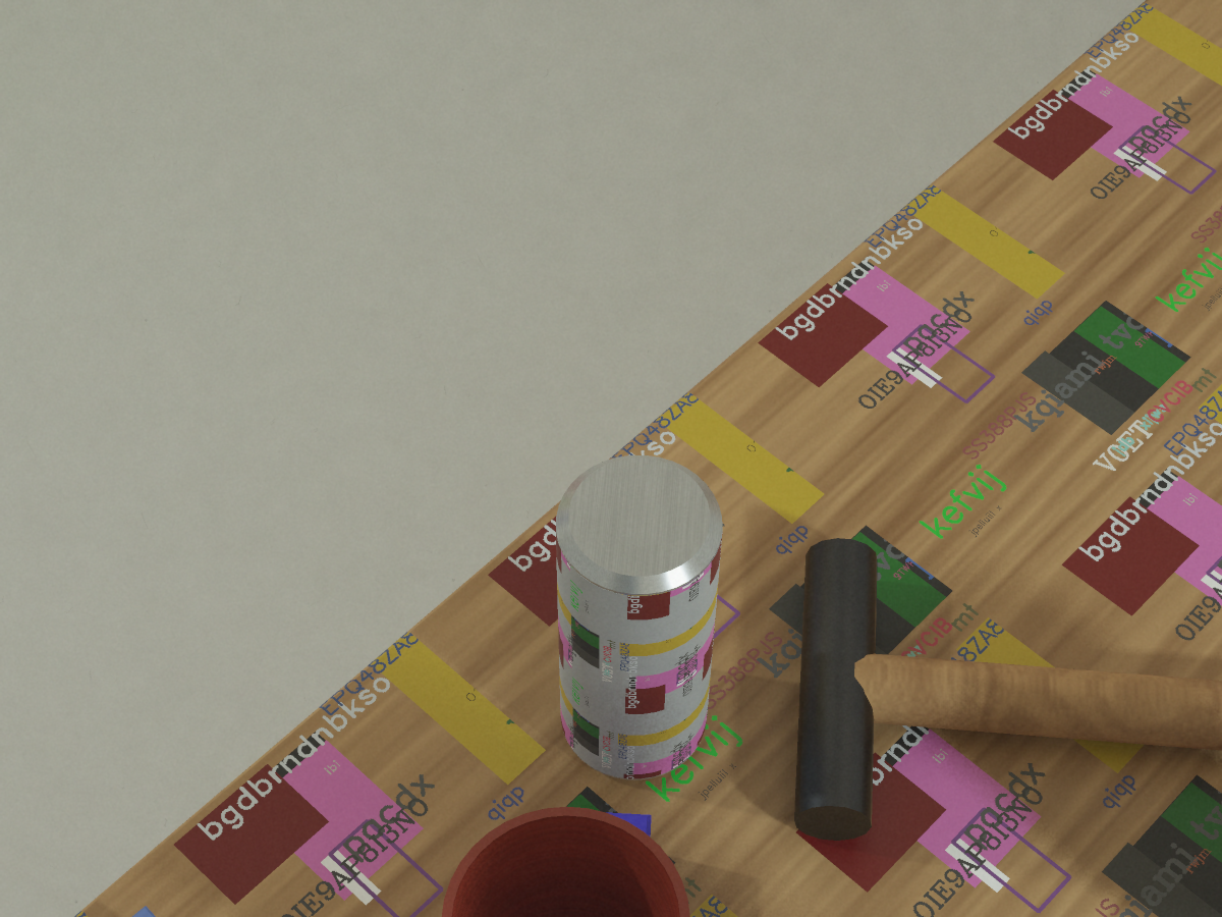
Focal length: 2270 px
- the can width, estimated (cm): 5.1
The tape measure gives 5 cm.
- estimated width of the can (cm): 5
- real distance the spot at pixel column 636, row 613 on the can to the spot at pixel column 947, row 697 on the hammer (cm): 14.5
